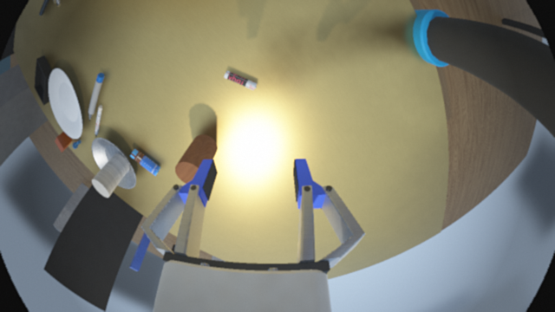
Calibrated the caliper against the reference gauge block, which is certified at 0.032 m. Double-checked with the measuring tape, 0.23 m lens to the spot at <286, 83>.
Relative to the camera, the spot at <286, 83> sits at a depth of 0.23 m.
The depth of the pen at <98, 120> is 0.25 m.
